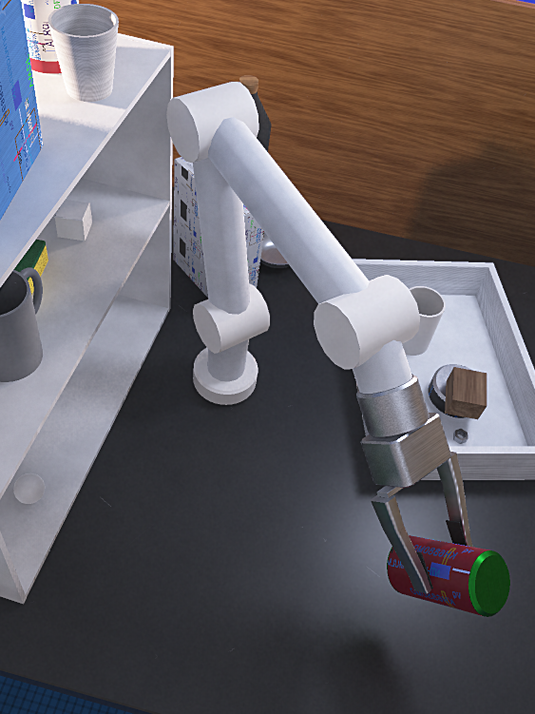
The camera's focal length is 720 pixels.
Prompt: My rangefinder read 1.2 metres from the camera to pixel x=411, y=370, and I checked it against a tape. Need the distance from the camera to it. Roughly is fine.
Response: 1.2 metres

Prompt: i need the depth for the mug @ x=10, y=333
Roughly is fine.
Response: 0.76 metres

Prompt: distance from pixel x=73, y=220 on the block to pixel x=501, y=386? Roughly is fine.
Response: 0.73 metres

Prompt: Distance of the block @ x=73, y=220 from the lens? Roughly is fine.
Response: 0.94 metres

